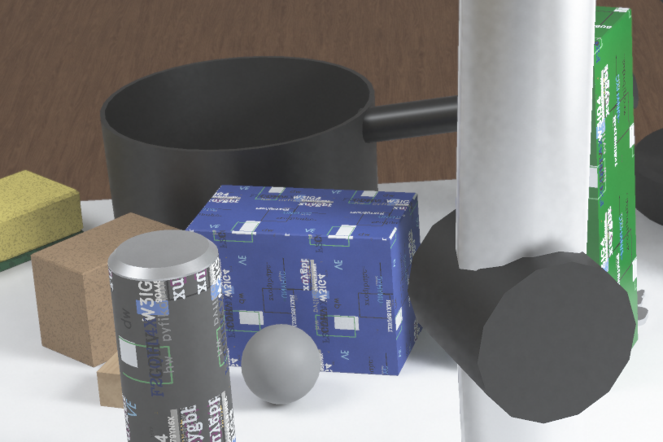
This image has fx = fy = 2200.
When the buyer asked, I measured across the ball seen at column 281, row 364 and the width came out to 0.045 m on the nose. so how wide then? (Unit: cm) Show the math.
Physical span = 4.5 cm (from the question)
No estimate is needed, so the answer is 4.5 cm.
